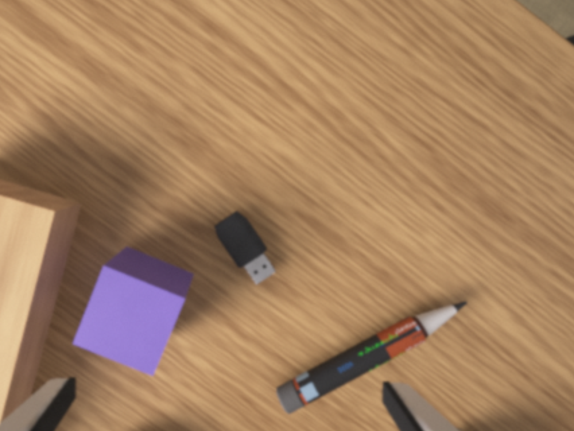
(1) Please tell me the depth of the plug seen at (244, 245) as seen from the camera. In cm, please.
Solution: 20.8
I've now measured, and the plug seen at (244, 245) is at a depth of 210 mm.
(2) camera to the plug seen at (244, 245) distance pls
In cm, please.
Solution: 21
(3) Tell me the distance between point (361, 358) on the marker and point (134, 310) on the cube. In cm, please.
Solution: 11.7
